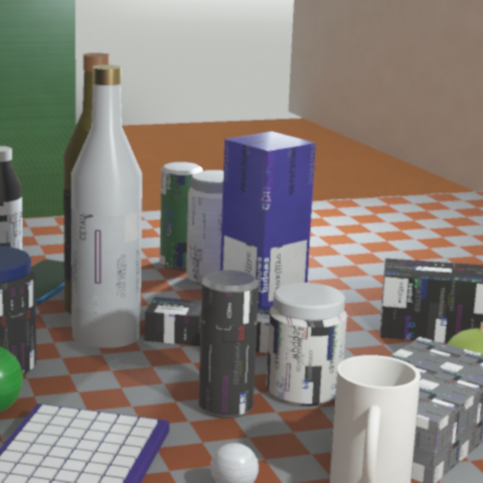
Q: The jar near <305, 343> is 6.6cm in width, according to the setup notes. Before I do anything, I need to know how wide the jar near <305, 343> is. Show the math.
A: True size ≈ 6.6 cm (given)
No estimate is needed, so the answer is 6.6 cm.
